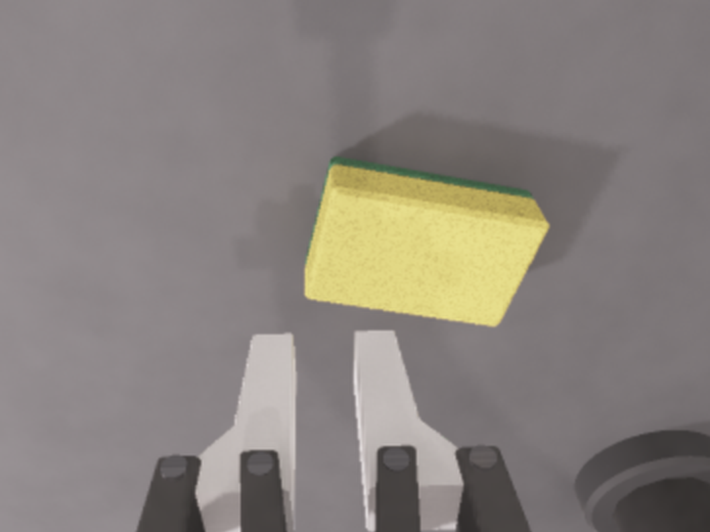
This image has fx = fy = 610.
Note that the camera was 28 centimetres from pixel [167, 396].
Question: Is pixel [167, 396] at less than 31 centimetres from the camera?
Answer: yes

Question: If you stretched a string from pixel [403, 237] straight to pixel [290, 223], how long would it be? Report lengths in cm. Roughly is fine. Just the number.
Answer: 5

